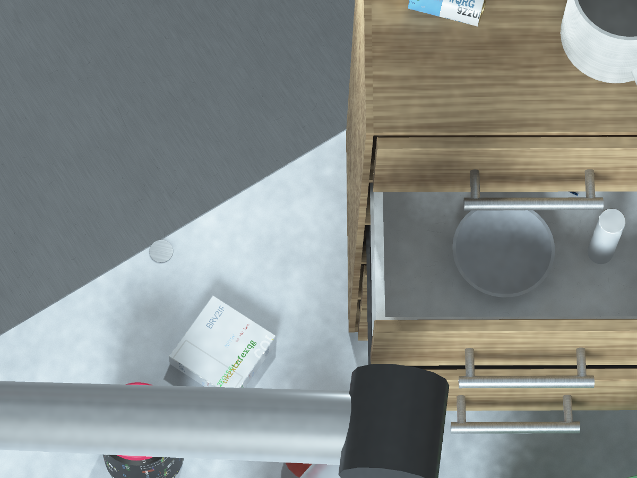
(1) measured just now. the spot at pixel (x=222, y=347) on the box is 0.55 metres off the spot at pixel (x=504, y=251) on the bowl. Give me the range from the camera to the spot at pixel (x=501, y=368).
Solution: 2.91 metres
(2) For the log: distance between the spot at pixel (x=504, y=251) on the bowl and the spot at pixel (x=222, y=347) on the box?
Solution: 0.55 metres
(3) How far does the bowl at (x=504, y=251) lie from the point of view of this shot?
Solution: 2.92 metres
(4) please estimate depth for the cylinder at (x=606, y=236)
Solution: 2.83 metres
